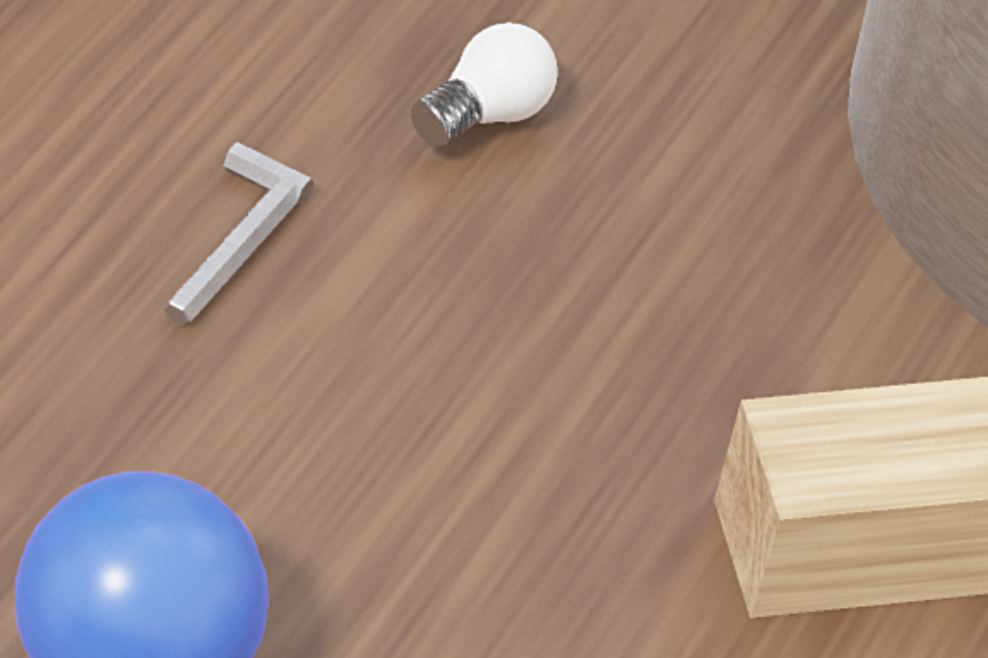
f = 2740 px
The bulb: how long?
39 mm

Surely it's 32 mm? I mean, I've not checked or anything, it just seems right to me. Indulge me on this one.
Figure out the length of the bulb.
39 mm

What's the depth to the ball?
585 mm

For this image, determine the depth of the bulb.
725 mm

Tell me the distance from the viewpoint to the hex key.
710 mm

